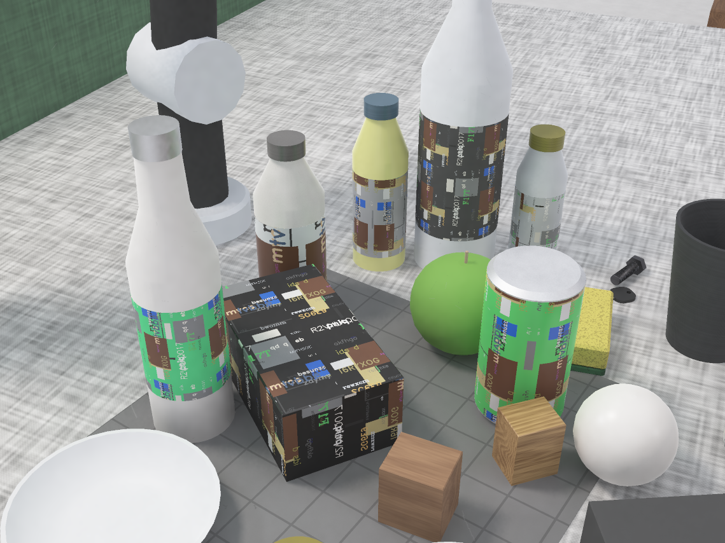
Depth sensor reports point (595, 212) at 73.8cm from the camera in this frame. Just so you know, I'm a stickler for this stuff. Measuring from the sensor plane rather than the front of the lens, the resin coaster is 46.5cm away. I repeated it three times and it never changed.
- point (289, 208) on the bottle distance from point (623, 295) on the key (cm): 25.8
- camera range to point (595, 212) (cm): 73.8
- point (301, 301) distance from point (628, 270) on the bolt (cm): 26.2
